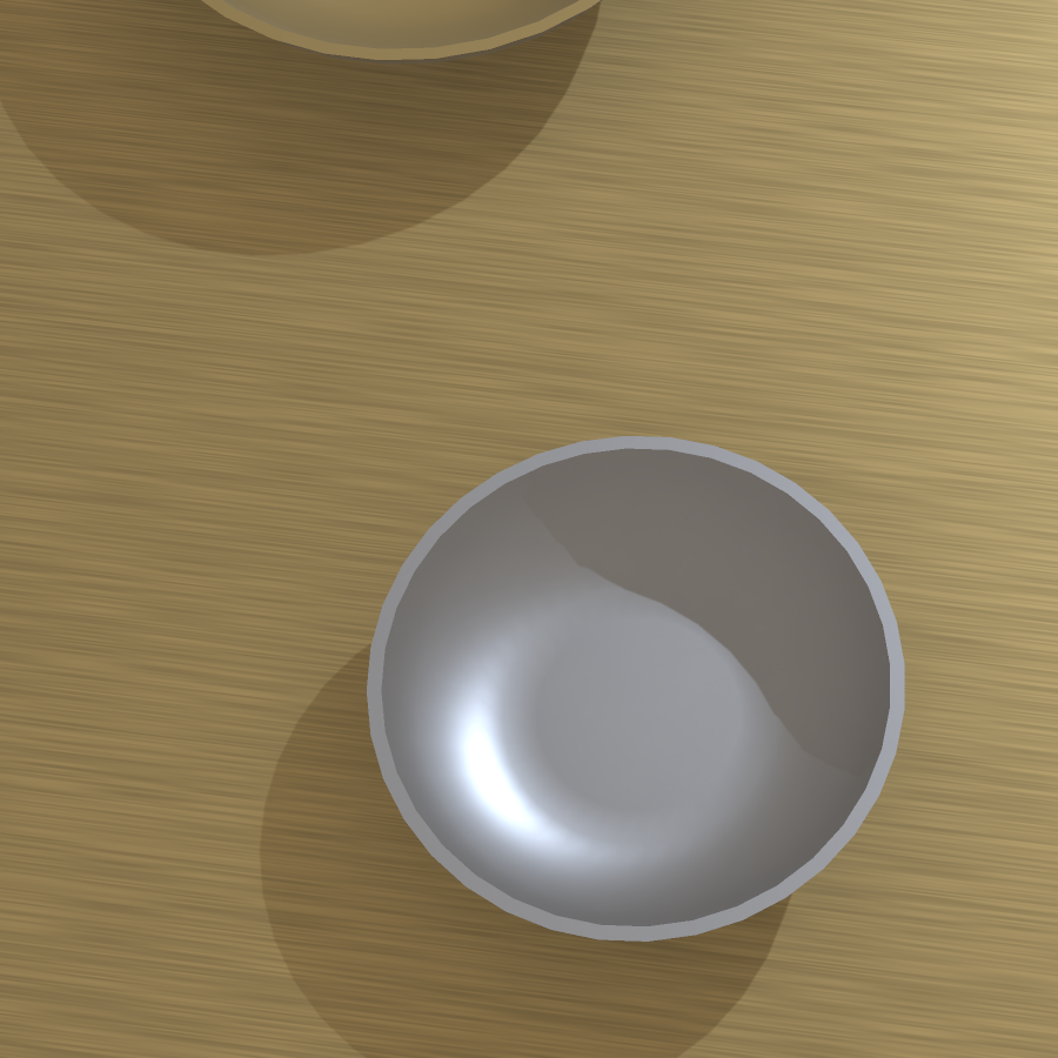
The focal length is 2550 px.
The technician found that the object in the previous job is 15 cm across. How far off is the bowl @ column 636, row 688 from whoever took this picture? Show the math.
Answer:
Real size ≈ 11.0 cm
Edge pixels: (367, 688), (904, 688)
Apparent size = 904 − 367 = 537 px
Distance from the camera = focal length × real size ÷ apparent size = 2550 × 11.0 ÷ 537 = 52.2 cm
